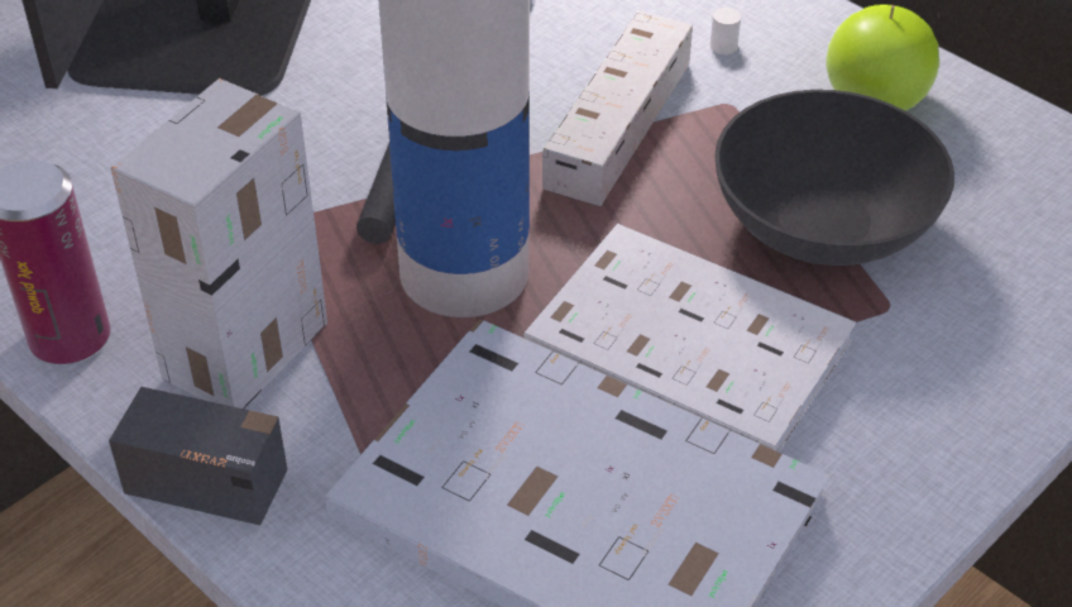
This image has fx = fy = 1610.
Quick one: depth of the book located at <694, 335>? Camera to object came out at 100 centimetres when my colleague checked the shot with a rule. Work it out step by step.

Distance from the camera: about 100.0 cm (as stated)
So the depth is 100.0 cm.
